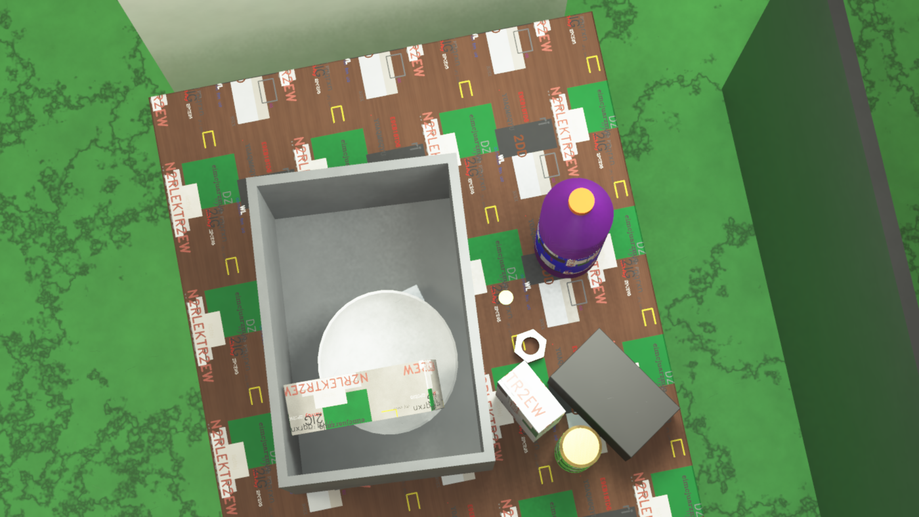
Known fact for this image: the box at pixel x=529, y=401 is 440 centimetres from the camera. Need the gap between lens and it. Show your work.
Depth = 440.0 cm (given)
Answer: 440.0 cm
